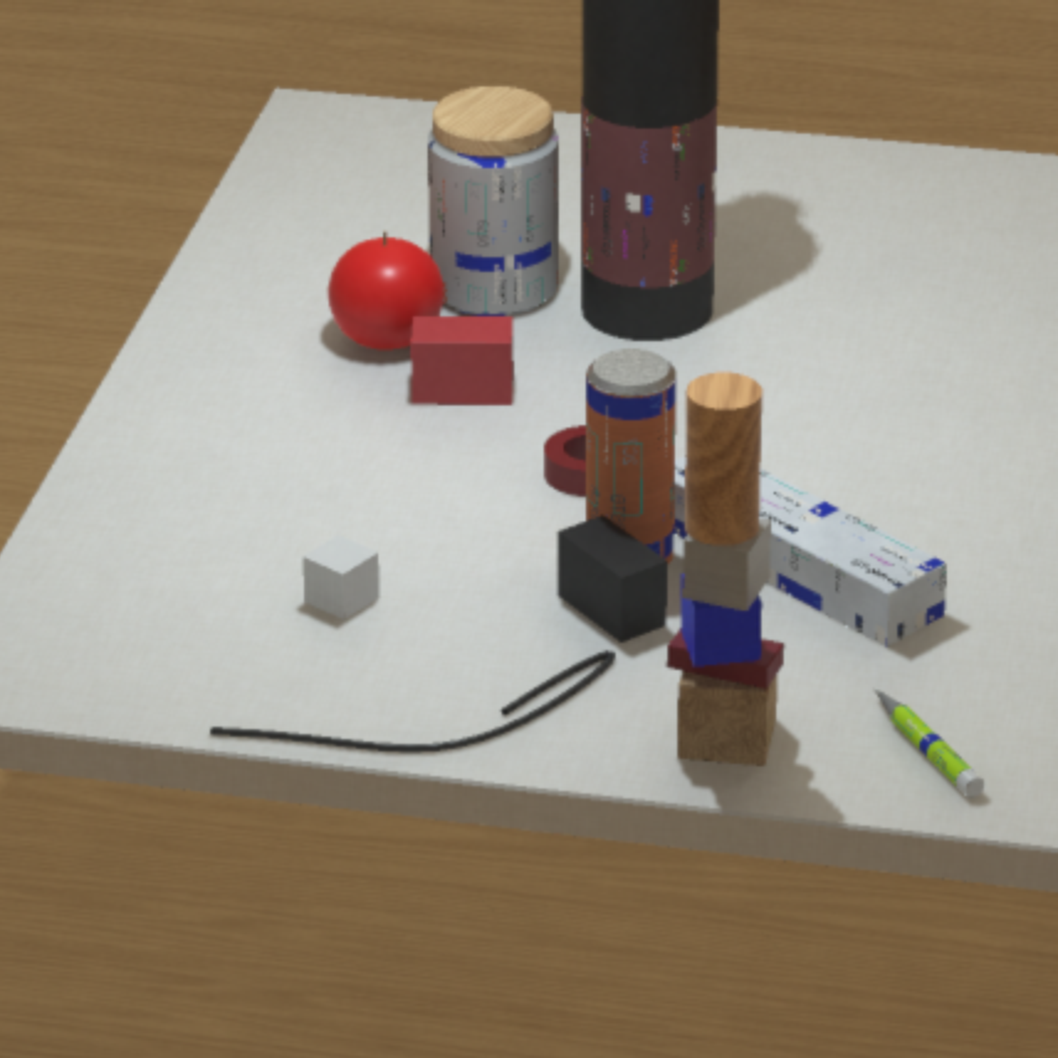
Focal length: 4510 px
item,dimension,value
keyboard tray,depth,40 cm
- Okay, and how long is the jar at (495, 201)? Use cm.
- 15 cm
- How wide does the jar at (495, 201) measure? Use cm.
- 8 cm
